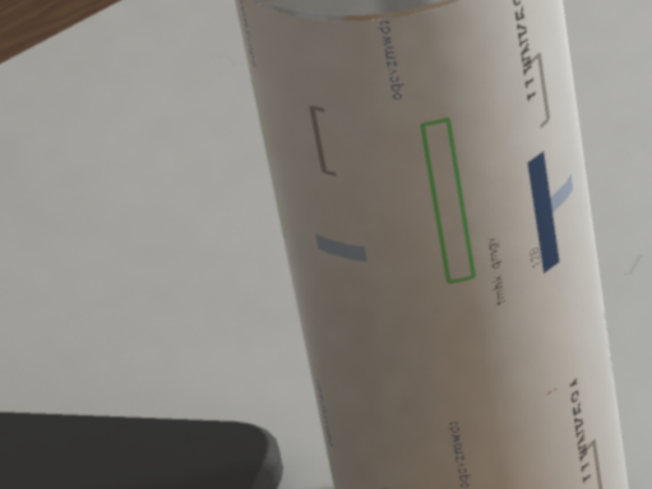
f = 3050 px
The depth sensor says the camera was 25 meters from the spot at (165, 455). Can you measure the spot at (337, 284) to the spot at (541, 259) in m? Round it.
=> approximately 0.03 meters
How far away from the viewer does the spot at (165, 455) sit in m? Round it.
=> About 0.59 meters, going by the photo. Is 25 meters a typo?
